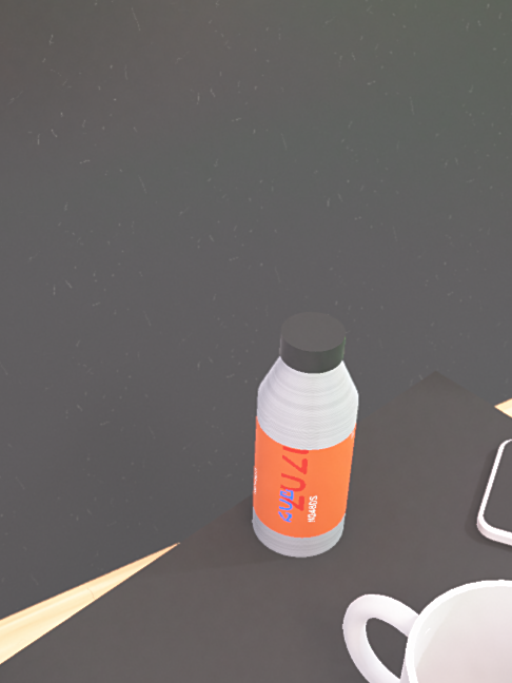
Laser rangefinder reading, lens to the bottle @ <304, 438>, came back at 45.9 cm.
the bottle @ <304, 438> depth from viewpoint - 45.9 cm
